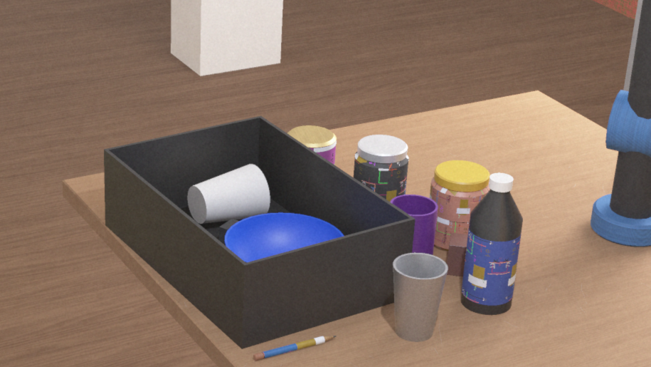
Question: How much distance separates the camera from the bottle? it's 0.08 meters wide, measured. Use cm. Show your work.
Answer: Physical span ~ 8.0 cm (from the question)
Edge pixels: (467, 240), (519, 247)
Apparent span = sqrt((519 - 467)**2 + (247 - 240)**2) = 52 px
Focal length ~ 1450 px
Depth = focal length * physical span / apparent span = 1450 * 8.0 / 52 = 223.1 cm
